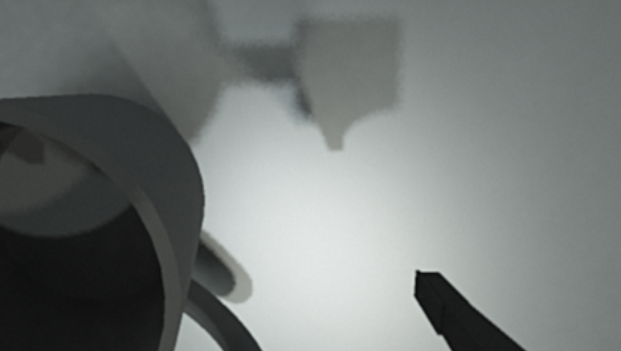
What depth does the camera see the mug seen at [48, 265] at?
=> 16.6 cm.
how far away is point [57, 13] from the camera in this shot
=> 15.6 cm.
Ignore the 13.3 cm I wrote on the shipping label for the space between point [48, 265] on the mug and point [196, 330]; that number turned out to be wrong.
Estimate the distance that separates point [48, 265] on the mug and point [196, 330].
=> 5.6 cm.
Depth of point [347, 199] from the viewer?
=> 18.2 cm.
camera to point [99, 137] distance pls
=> 9.2 cm.
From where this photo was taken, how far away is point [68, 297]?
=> 16.8 cm.
